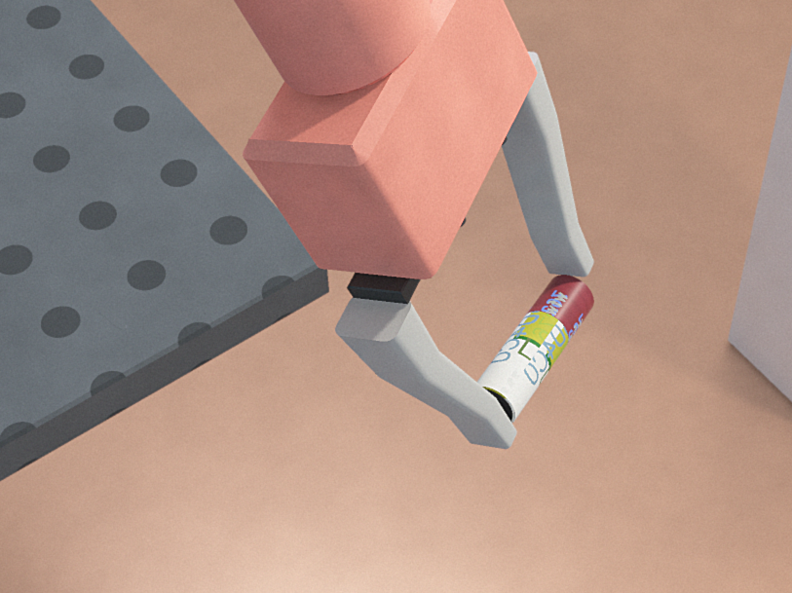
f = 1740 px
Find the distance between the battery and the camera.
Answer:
About 60.9 centimeters from the camera.
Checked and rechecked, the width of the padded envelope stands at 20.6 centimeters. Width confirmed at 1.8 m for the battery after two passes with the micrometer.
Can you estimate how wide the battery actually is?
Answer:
I think there's been a mix-up: it looks like 1.8 centimeters, not 1.8 m.
